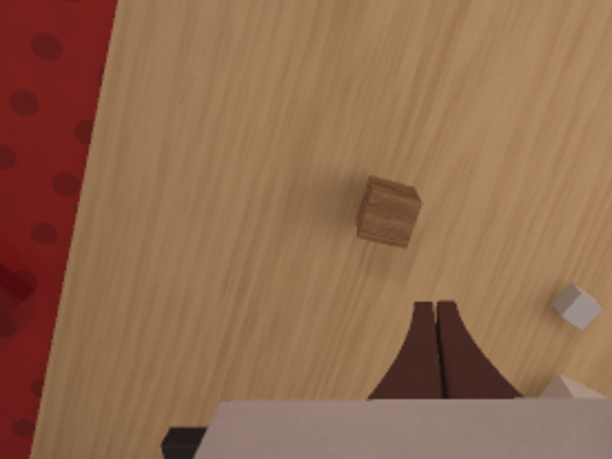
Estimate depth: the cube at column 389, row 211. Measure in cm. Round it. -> Around 29 centimetres
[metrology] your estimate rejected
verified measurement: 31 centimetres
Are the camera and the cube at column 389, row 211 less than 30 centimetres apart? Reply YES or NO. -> NO
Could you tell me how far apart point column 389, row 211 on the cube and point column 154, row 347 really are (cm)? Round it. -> Around 21 centimetres
